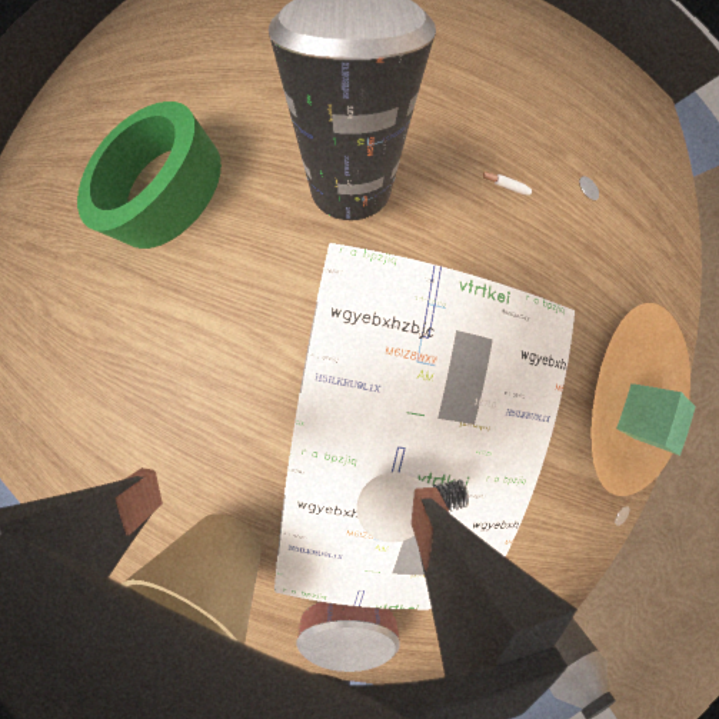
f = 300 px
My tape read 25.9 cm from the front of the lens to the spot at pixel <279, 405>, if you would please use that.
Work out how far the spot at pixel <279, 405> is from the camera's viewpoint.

25.9 cm.

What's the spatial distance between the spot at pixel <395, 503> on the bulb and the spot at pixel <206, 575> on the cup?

Around 15.2 cm.

